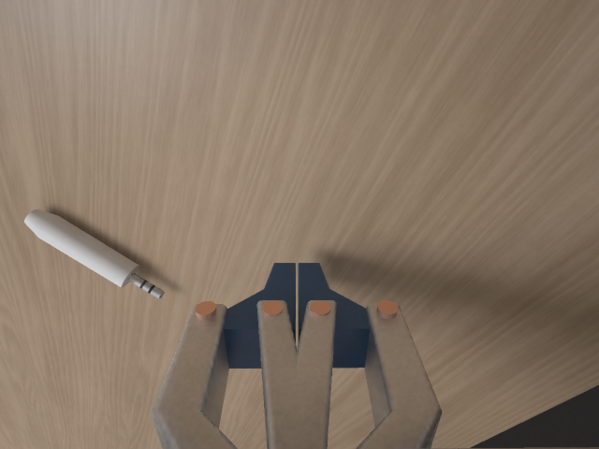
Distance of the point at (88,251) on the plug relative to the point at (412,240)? 11.2 centimeters.
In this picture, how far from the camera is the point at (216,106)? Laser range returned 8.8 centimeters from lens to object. 8.8 centimeters.
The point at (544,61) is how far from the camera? 6.5 centimeters.
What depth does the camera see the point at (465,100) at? 7.2 centimeters.
